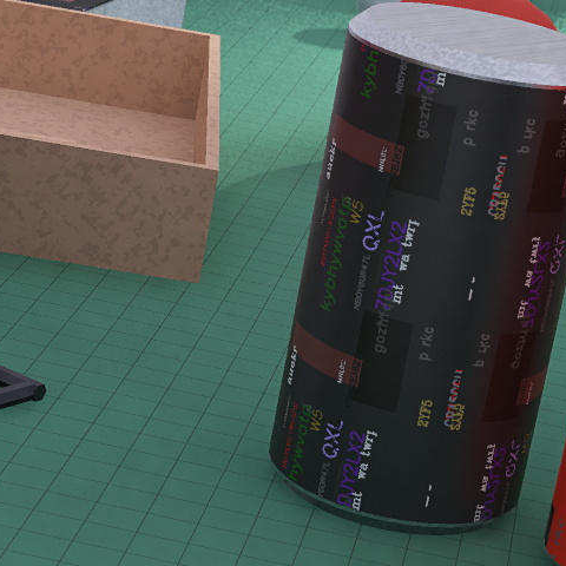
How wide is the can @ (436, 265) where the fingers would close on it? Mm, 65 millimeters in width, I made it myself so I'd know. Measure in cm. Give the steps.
Real size = 6.5 cm (your figure)
There's nothing to calculate: the width is 6.5 cm.
